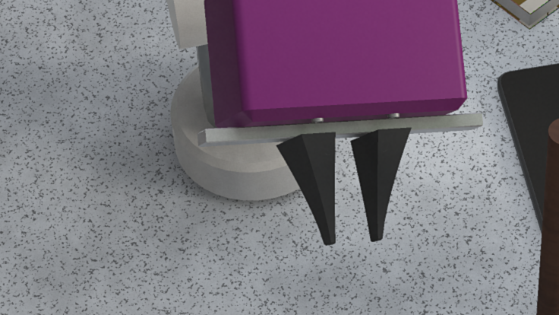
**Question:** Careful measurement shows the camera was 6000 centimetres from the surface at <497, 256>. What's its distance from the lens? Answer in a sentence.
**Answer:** About 124 centimetres, going by the photo. Is 6000 centimetres a typo?

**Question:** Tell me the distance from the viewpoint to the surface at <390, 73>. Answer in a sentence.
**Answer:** The depth is 89.2 centimetres.

